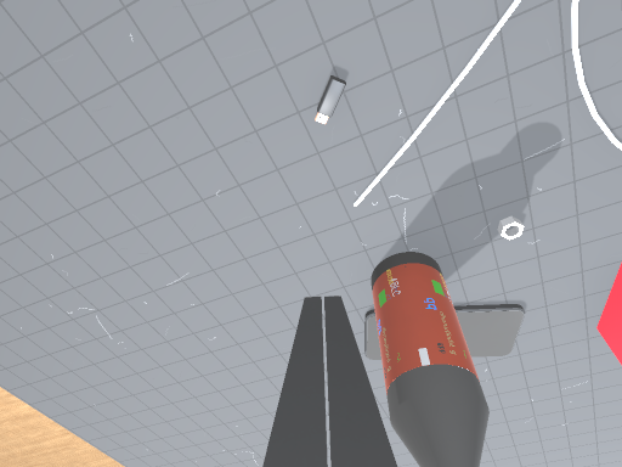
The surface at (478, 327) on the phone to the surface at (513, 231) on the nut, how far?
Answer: Roughly 11.4 cm in a straight line.
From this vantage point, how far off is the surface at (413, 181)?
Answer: Somewhere near 31.5 cm.
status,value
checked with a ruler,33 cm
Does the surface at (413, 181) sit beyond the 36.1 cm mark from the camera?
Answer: no
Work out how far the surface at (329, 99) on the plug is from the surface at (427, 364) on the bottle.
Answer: It comes to 19.3 cm.
